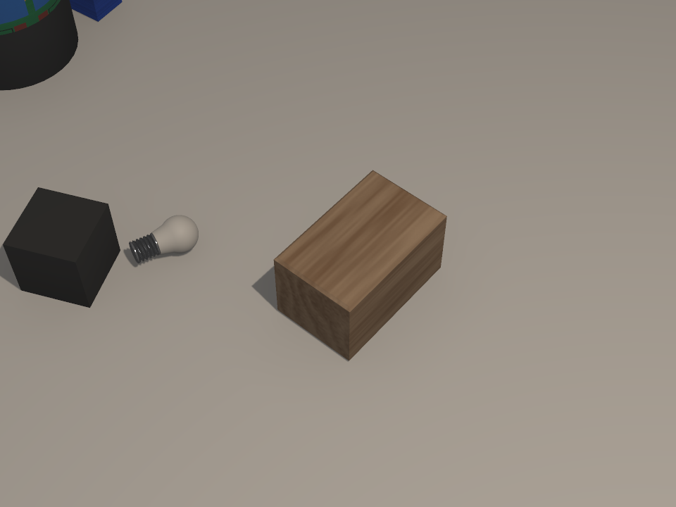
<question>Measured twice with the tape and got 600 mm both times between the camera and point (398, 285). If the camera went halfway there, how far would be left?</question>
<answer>300 mm</answer>
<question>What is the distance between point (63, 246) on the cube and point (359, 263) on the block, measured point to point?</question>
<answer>about 163 mm</answer>
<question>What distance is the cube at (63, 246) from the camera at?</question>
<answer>about 597 mm</answer>
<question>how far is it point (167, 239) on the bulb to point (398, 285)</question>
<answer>about 139 mm</answer>
